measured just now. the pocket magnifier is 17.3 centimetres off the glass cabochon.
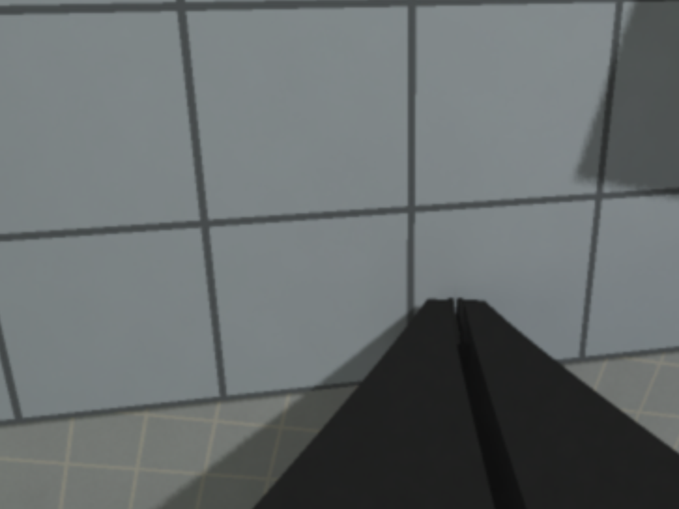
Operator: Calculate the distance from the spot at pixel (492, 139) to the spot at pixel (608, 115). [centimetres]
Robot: 2.3
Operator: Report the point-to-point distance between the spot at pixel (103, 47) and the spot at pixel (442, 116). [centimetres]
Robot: 5.8
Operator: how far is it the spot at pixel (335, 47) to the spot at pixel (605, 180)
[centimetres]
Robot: 5.9
